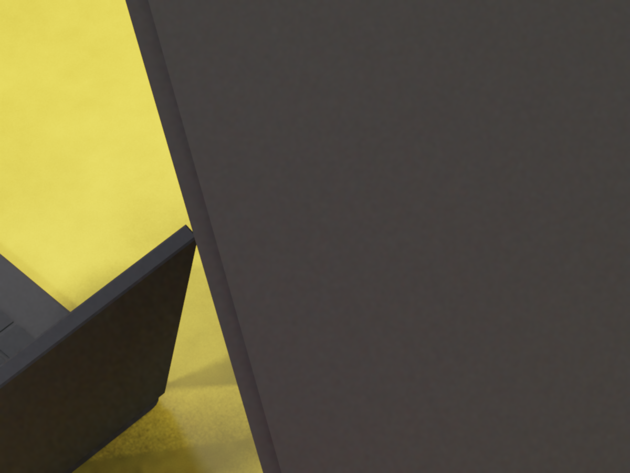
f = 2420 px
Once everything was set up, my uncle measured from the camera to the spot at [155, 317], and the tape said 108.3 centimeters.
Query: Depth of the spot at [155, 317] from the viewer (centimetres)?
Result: 108.3 centimeters.
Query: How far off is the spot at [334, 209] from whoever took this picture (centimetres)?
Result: Roughly 65 centimeters.
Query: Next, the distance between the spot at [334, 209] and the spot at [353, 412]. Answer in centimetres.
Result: Roughly 8.8 centimeters.
